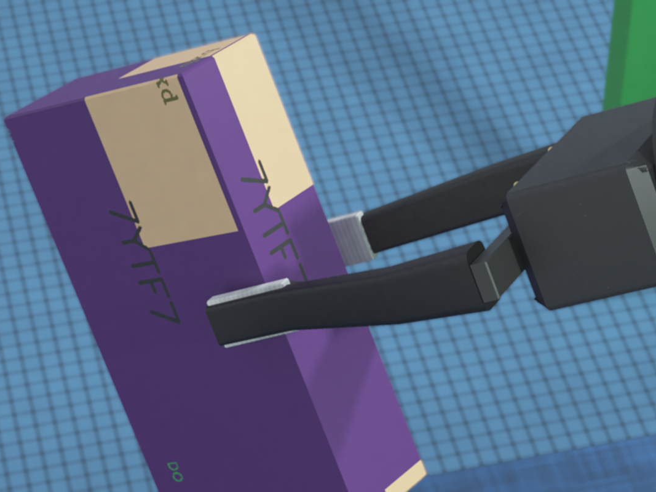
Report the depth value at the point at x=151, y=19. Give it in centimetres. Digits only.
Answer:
266.3
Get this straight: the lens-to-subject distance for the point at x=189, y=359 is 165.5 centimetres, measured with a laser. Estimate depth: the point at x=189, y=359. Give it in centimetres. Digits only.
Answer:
165.5
